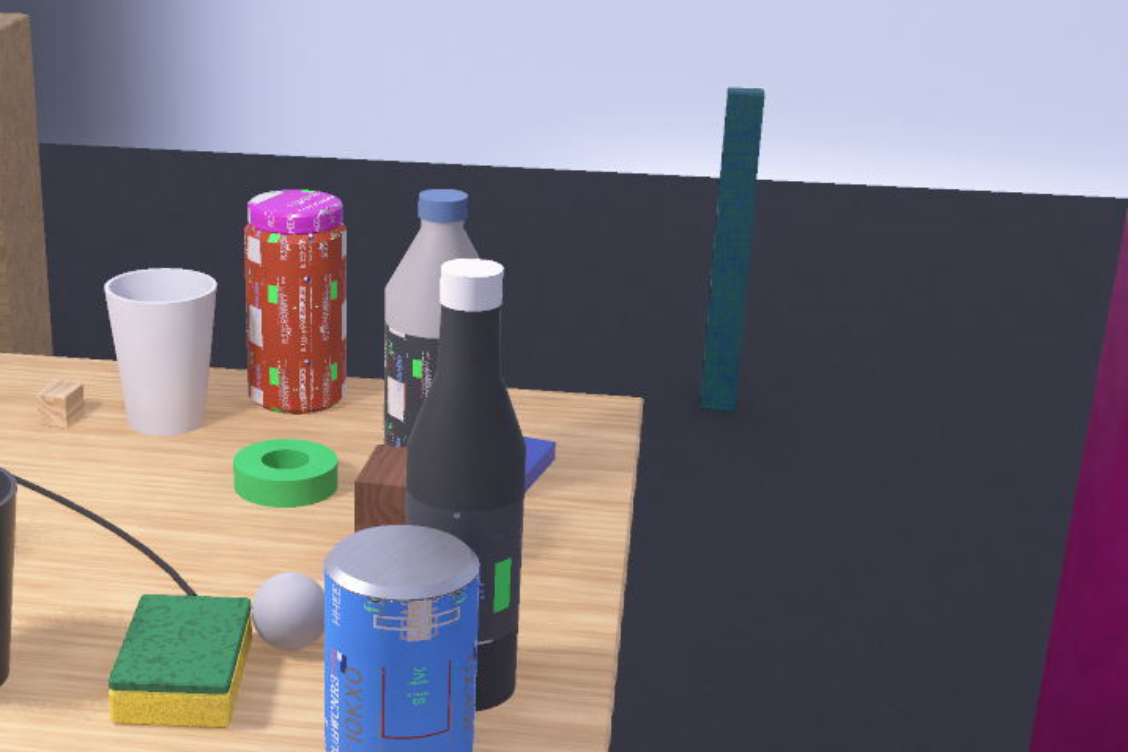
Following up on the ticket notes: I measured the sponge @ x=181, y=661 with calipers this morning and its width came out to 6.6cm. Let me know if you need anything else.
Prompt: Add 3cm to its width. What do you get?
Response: 9.6cm

